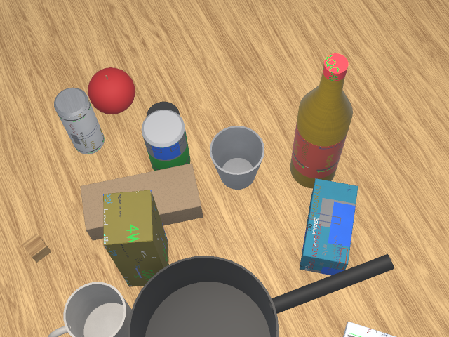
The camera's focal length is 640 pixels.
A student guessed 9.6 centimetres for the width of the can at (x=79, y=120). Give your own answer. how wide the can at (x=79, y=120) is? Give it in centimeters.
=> Around 5 centimetres.
